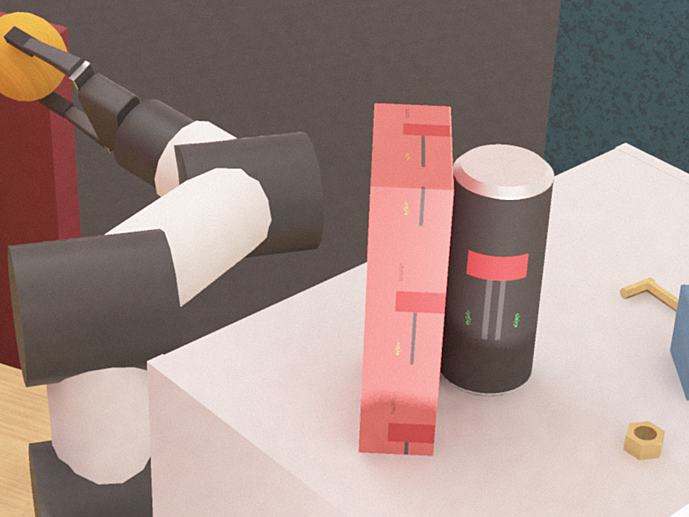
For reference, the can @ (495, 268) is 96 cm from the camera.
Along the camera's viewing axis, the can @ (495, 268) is 96 cm out.
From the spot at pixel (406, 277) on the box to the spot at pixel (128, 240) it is 46 cm.
